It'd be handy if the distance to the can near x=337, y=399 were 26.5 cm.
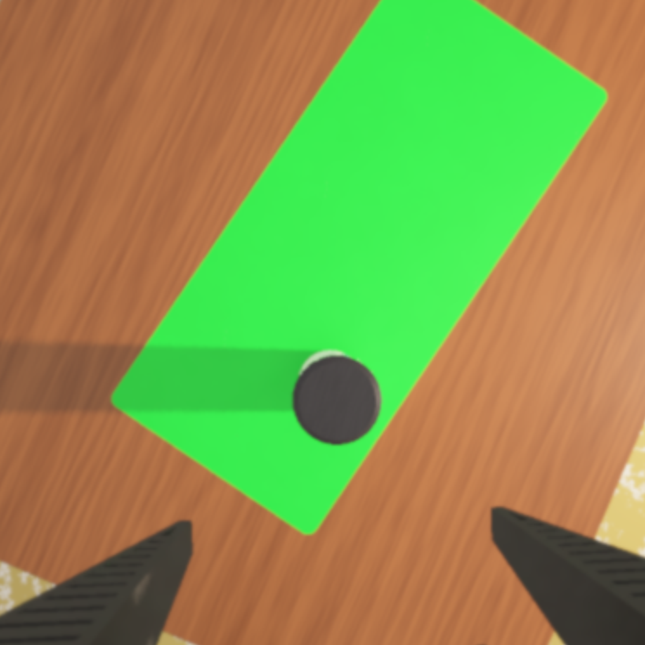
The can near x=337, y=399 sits 26.1 cm from the camera.
